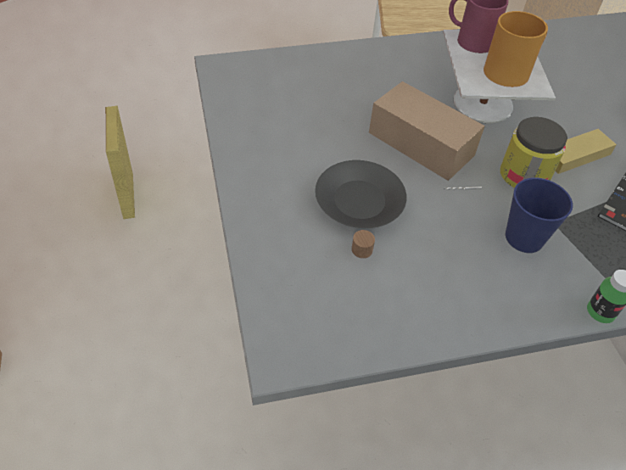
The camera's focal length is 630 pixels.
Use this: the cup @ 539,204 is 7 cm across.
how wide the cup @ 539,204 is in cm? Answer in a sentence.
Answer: The physical width of the cup @ 539,204 comes out to 7 centimetres.
